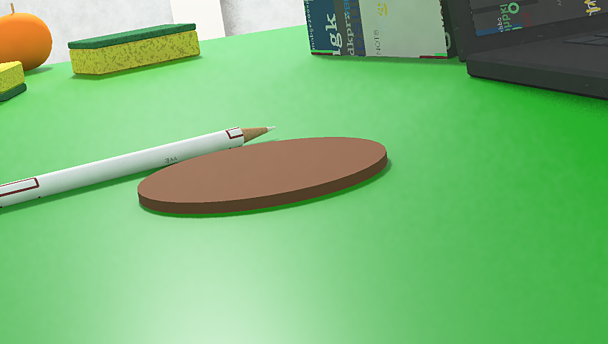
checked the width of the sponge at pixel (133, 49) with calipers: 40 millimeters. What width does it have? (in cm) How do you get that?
Real size ≈ 4.0 cm, as given
So the width is 4.0 cm.
